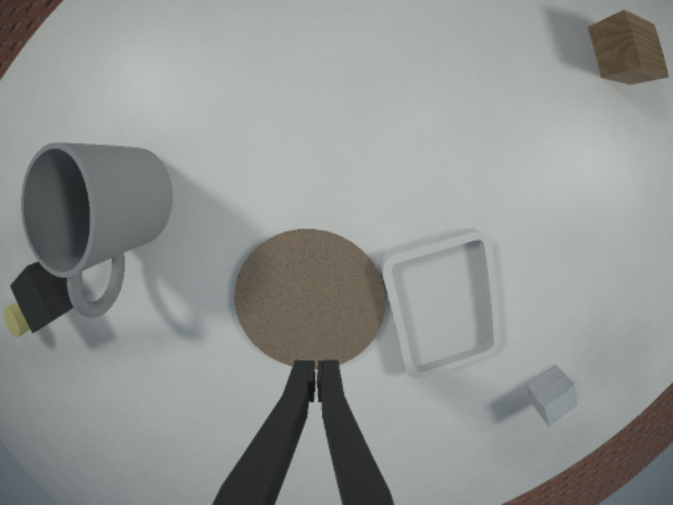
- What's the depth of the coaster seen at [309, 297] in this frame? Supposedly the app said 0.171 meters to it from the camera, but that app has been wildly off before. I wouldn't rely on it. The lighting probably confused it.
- Approx. 0.191 meters
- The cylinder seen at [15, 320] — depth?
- Approx. 0.172 meters
